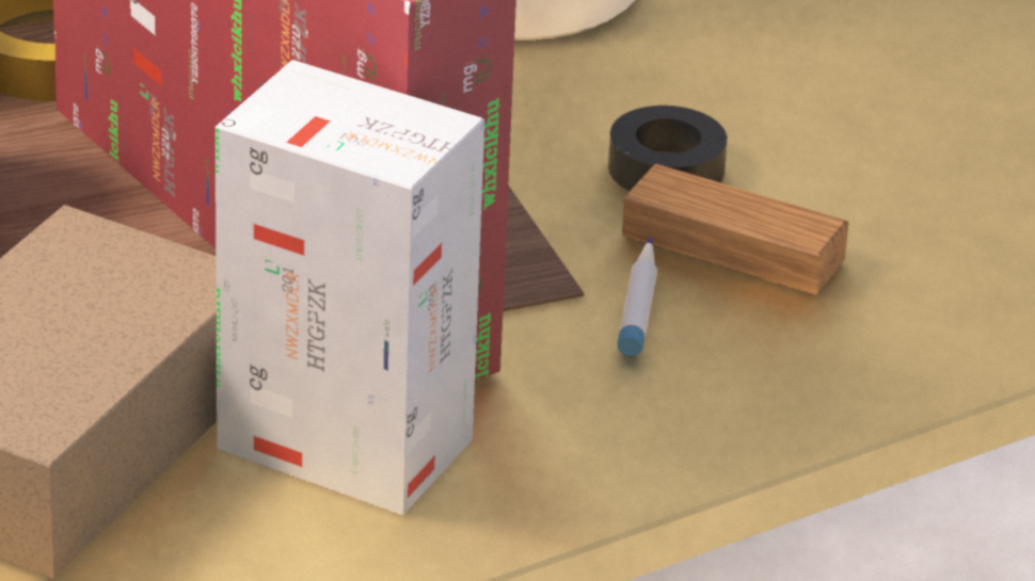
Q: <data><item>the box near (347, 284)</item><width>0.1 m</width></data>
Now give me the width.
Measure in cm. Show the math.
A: Real size: about 10.0 cm, as given
No estimate is needed, so the answer is 10.0 cm.
